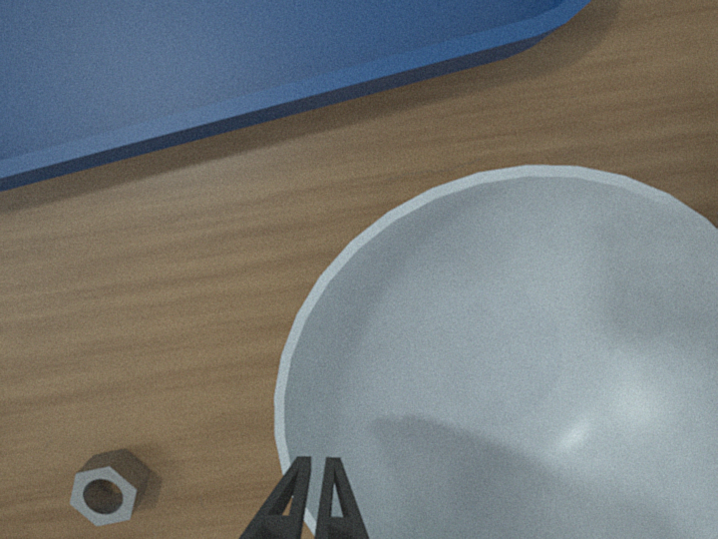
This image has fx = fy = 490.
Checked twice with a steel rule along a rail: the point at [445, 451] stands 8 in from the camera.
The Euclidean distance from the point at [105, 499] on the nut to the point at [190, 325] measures 3.5 in.
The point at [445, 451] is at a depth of 8 in.
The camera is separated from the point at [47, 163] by 6.1 in.
